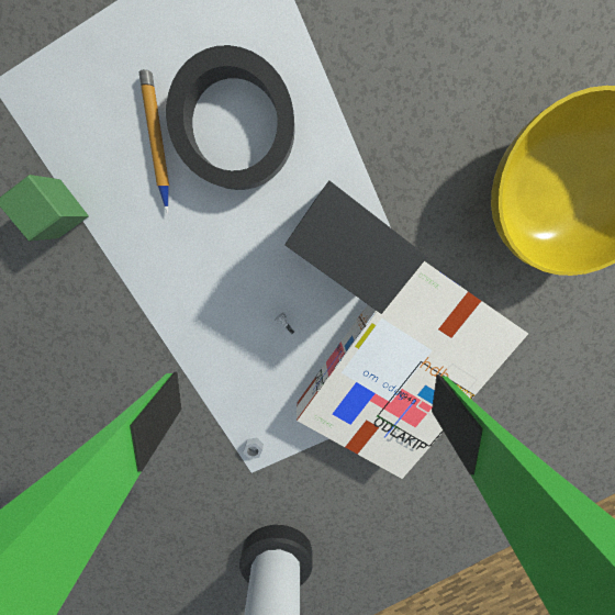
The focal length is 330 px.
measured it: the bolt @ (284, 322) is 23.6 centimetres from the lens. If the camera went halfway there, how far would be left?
11.8 centimetres
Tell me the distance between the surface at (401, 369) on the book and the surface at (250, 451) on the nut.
approximately 14 centimetres
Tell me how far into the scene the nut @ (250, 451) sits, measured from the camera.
approximately 26.8 centimetres
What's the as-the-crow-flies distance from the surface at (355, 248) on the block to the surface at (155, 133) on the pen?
approximately 14.3 centimetres
